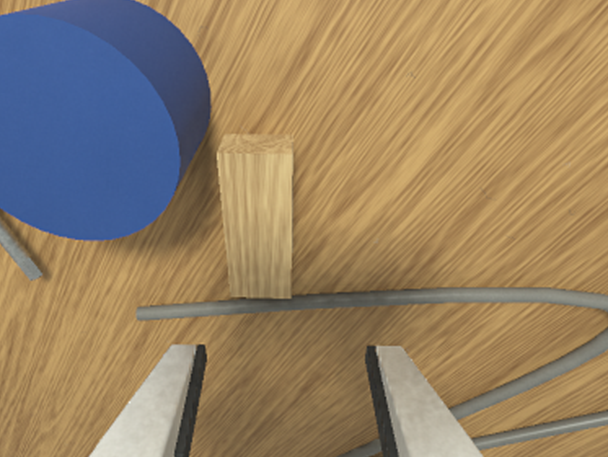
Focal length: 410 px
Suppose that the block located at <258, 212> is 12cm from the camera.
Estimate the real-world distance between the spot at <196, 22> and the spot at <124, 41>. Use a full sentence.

Between the spot at <196, 22> and the spot at <124, 41>, the distance is 3cm.

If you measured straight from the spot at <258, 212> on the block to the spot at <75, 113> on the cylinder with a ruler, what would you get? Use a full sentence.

Measured point to point, the spot at <258, 212> on the block and the spot at <75, 113> on the cylinder are 6cm apart.

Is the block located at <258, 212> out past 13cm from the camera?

no

